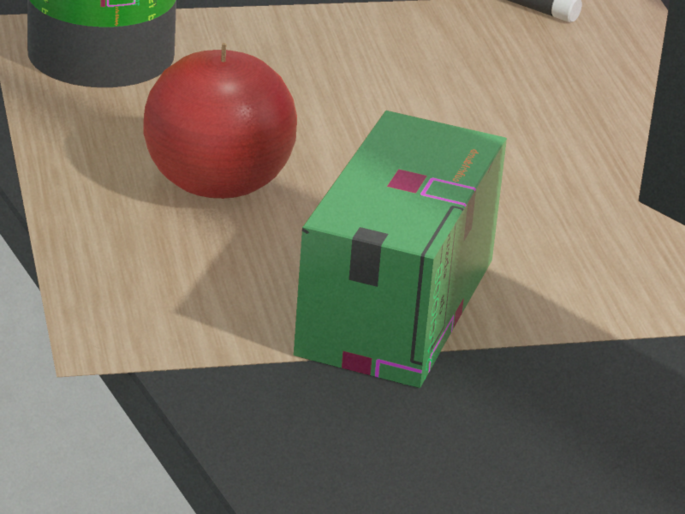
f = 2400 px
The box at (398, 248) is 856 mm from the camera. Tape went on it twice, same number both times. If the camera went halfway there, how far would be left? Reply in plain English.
Going by the figure you gave, it's 428 mm.
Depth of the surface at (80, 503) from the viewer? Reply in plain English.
The surface at (80, 503) is at a depth of 1746 mm.
